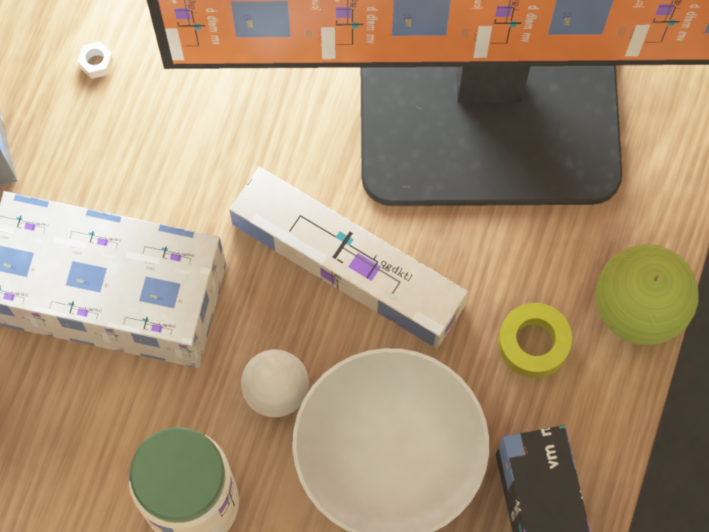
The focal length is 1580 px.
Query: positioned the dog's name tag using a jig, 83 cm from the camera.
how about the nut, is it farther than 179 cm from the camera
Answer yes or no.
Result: No.
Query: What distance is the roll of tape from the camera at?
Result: It's about 129 cm away.
